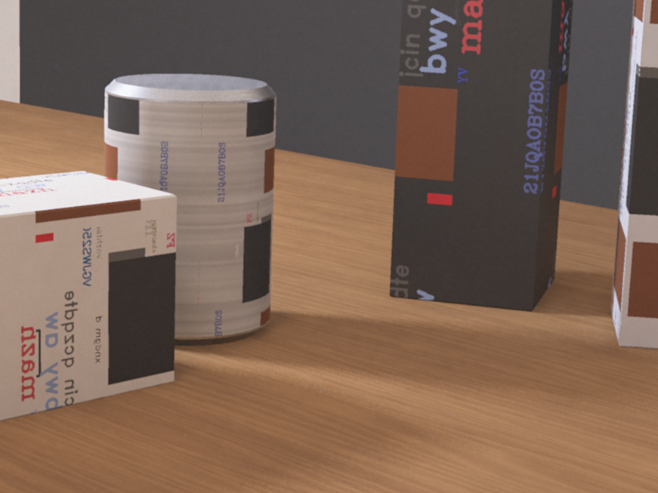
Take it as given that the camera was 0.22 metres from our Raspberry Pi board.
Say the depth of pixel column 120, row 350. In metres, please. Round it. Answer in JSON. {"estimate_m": 0.57}
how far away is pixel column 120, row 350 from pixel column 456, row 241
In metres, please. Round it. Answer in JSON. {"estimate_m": 0.21}
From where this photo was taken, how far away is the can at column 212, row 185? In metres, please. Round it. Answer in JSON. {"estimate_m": 0.62}
